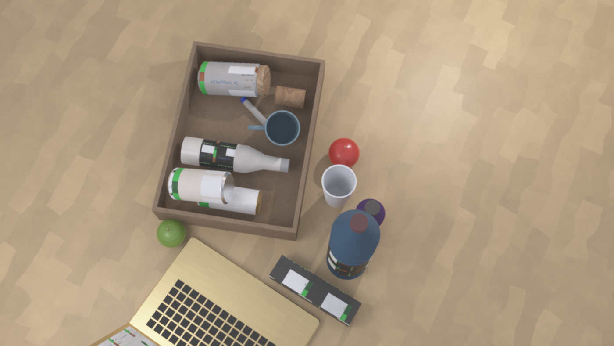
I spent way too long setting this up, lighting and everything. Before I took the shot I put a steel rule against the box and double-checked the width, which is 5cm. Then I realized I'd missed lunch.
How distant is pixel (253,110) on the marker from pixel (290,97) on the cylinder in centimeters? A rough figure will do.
About 8cm
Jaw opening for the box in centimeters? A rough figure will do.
5cm
